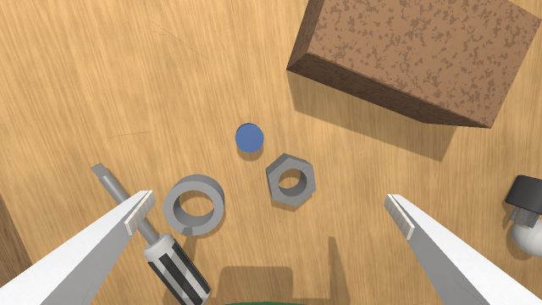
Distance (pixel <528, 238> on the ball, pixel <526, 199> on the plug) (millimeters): 44
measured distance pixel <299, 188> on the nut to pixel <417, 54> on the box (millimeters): 130
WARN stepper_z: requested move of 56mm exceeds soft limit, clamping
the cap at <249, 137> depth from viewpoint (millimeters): 179
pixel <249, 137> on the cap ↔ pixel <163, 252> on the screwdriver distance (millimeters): 116
